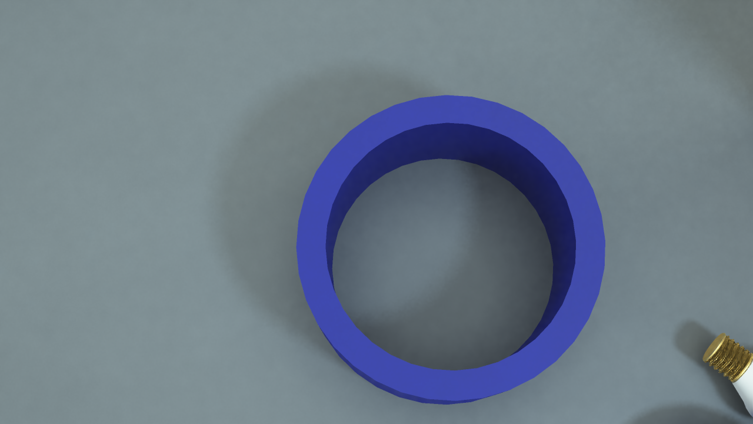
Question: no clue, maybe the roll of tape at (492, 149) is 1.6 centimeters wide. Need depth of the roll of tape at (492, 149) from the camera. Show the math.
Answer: Physical size ≈ 9.3 cm
Edges: (314, 316), (587, 179)
Apparent size = √((587 − 314)² + (316 − 179)²) = 305 px
Focal length ≈ 1160 px
Distance from the camera = focal length × physical size ÷ apparent size = 1160 × 9.3 ÷ 305 = 35.4 cm
